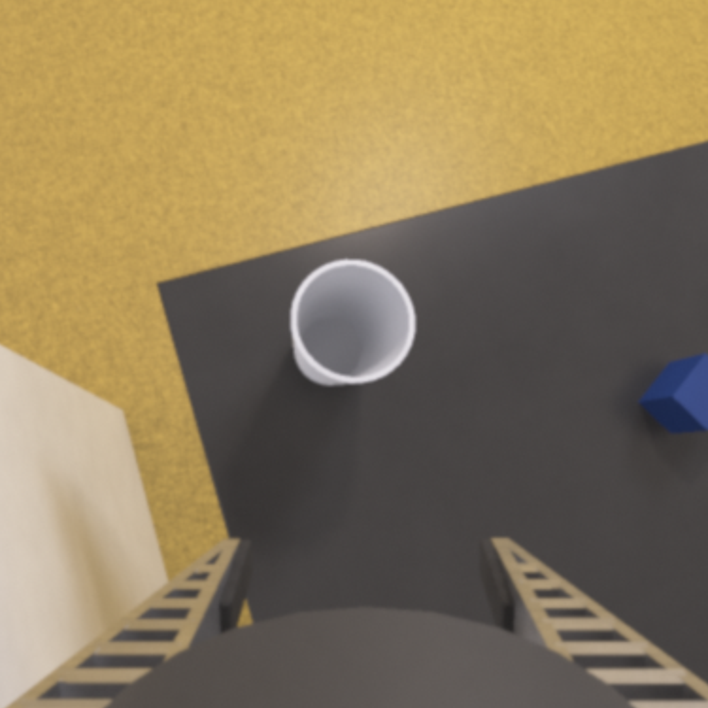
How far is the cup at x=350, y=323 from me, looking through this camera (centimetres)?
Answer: roughly 48.5 cm
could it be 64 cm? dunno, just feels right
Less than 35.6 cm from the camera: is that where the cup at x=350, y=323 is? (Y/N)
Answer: N
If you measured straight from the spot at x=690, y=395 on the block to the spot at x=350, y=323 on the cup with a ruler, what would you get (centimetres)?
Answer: roughly 26.3 cm
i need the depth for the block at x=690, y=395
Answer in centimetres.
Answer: roughly 48.8 cm
